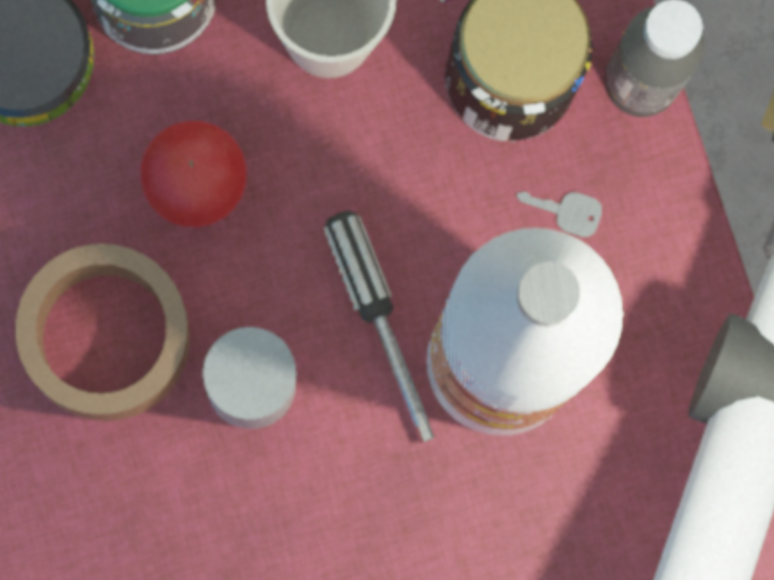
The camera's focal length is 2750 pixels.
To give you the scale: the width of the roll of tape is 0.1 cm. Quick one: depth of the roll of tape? Approximately 1.61m
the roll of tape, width Roughly 0.1m. The 0.1 cm figure must have the wrong number or unit.
